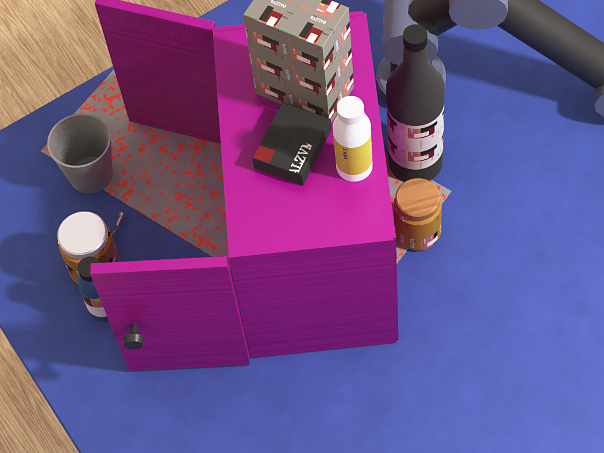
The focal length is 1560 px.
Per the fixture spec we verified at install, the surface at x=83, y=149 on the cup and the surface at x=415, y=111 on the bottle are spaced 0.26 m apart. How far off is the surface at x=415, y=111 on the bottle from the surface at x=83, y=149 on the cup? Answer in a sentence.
A straight line from the surface at x=83, y=149 on the cup to the surface at x=415, y=111 on the bottle would be 0.26 m long.
